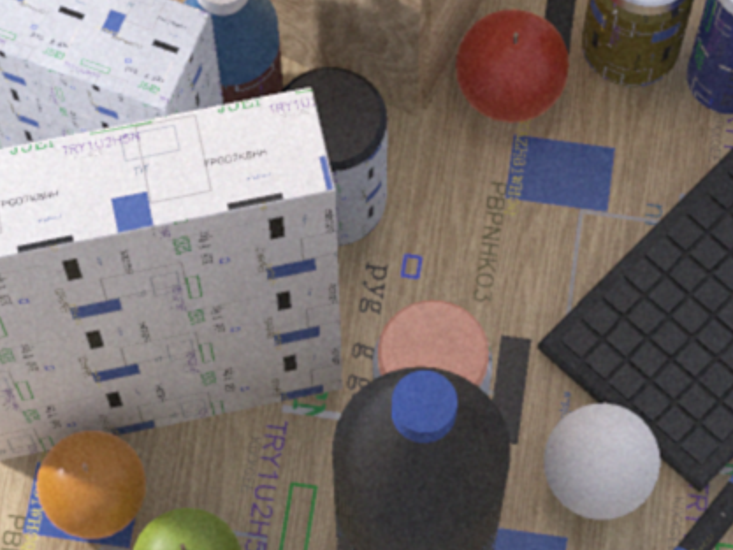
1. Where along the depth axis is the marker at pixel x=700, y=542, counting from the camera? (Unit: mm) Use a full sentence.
Relative to the camera, the marker at pixel x=700, y=542 sits at a depth of 1376 millimeters.
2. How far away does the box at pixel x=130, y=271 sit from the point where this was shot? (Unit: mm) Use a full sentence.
The camera is separated from the box at pixel x=130, y=271 by 1186 millimeters.
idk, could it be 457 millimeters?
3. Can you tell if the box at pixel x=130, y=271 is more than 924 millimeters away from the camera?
yes
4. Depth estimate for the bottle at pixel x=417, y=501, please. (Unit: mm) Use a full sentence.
The camera depth at the bottle at pixel x=417, y=501 is 1140 millimeters.
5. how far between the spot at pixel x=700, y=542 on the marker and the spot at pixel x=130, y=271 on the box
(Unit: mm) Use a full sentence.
As the crow flies, the spot at pixel x=700, y=542 on the marker to the spot at pixel x=130, y=271 on the box is 395 millimeters.
